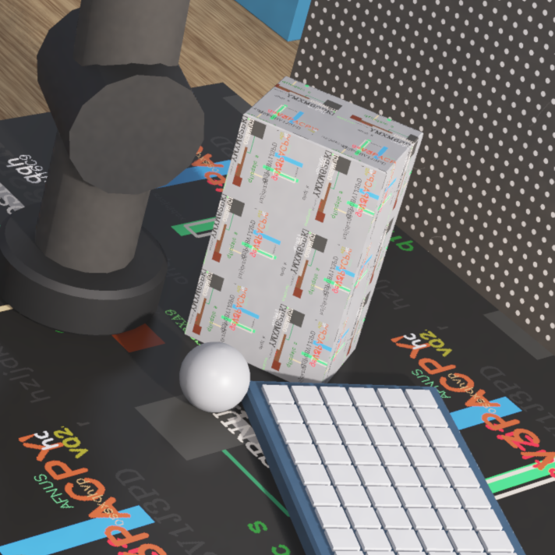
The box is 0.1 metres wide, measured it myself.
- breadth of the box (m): 0.1
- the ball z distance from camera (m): 1.3
